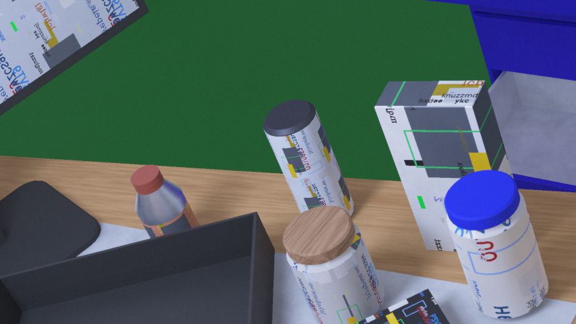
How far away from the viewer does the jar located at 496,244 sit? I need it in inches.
42.6
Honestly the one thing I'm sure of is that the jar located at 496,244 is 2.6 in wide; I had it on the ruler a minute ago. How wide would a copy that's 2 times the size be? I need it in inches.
5.2
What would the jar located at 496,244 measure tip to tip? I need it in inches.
5.3
